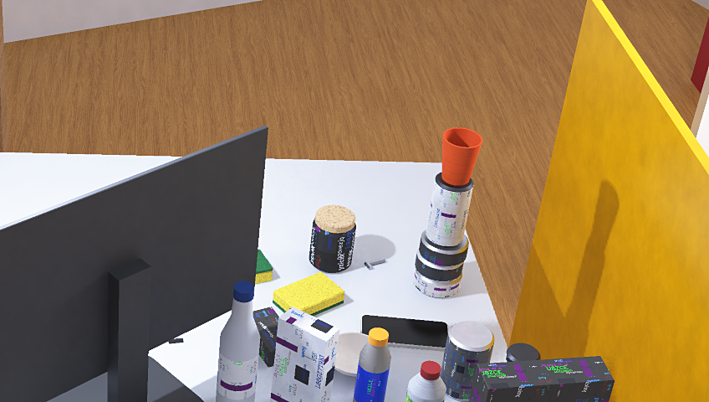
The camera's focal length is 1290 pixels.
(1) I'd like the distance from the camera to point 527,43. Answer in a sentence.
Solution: The camera is 5.12 m from point 527,43.
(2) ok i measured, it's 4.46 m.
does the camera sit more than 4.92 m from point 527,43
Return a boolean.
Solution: False
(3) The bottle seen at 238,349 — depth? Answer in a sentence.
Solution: It's 1.65 m away.
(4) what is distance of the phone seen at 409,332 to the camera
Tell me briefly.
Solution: Depth: 1.9 m.
